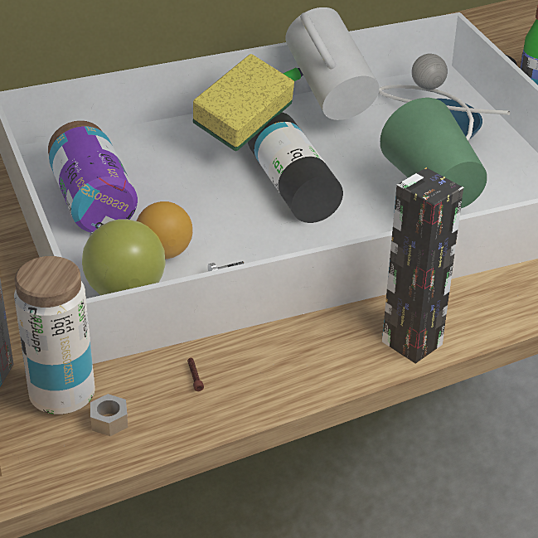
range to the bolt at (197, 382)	114.8cm.
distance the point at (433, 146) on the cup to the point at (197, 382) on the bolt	34.6cm.
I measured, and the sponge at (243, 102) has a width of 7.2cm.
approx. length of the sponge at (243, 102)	10.7cm.
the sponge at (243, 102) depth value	136.7cm.
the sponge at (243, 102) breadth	7.2cm.
